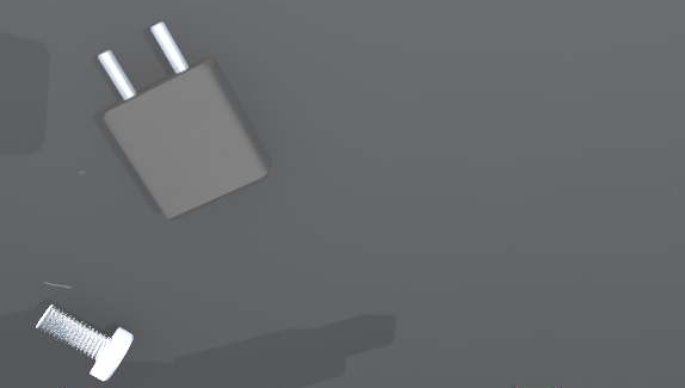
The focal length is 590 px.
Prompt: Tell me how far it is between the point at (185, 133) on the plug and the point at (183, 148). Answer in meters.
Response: About 0.005 m

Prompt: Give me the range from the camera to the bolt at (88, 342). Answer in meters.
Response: About 0.212 m

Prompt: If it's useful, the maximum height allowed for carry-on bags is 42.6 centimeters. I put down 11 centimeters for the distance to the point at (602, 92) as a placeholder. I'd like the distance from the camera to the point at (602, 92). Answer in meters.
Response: About 0.186 m

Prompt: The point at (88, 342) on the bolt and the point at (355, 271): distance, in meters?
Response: About 0.1 m

